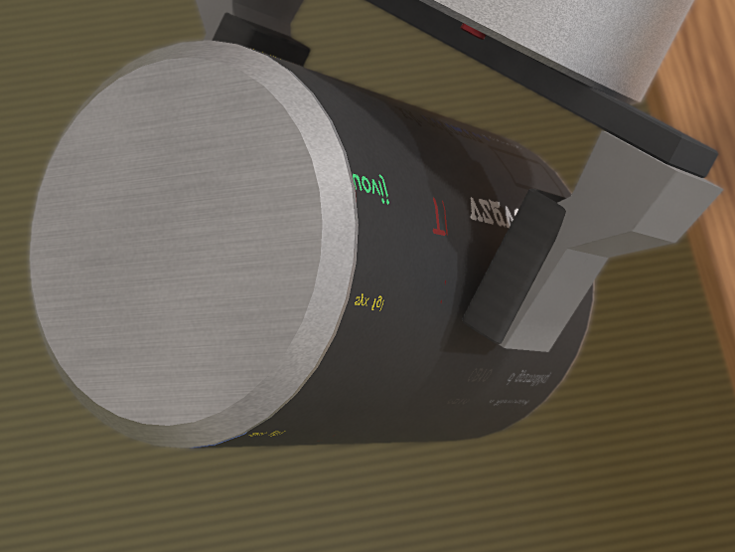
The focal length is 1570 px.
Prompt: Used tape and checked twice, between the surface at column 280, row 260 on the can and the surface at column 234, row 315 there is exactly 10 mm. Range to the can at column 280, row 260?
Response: about 204 mm

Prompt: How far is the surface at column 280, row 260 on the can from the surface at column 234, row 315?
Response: 10 mm

